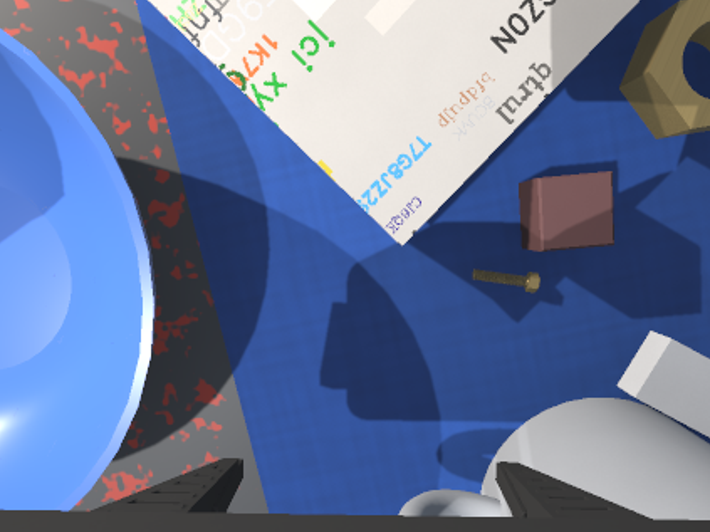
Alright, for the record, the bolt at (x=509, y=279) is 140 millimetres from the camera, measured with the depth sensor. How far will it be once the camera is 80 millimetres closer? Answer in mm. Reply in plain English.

That would be 60 millimetres.

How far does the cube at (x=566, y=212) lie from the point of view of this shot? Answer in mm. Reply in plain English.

It's 125 millimetres away.

